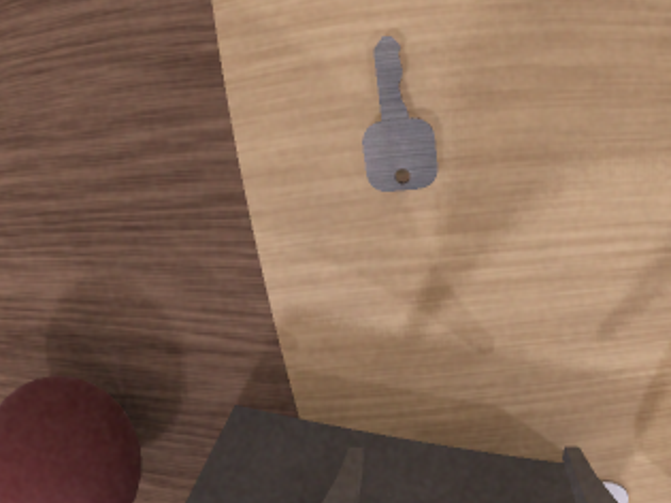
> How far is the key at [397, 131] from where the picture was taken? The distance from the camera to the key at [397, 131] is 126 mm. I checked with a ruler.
126 mm
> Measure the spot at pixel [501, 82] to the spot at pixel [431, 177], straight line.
about 30 mm
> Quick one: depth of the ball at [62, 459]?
about 126 mm
